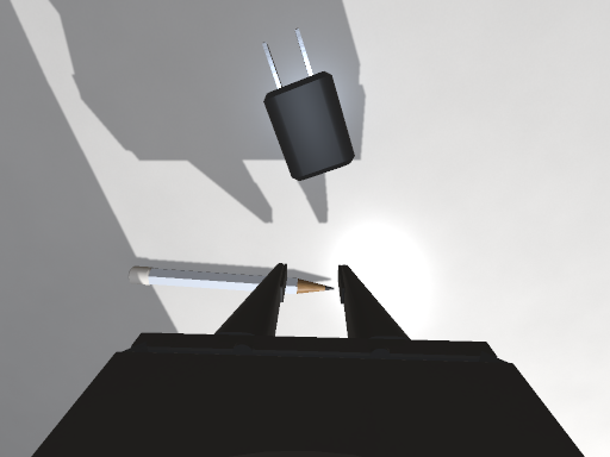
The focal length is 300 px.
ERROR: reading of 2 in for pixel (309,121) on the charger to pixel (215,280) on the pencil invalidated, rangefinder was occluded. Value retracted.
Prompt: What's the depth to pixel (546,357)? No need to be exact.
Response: 7 in.

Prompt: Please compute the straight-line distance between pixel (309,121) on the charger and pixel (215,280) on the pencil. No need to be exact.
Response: 4 in.

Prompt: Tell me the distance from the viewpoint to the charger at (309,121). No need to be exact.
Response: 4 in.

